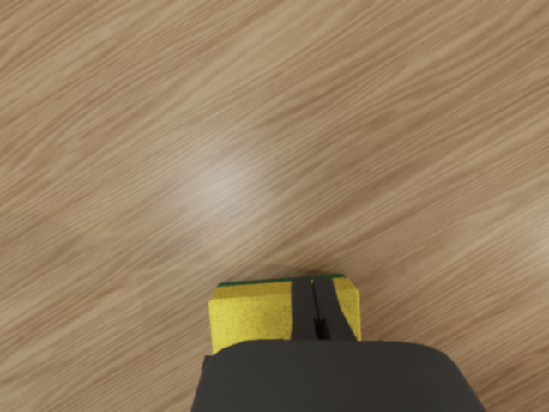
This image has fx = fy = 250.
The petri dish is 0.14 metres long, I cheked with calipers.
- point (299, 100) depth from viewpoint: 0.17 metres.
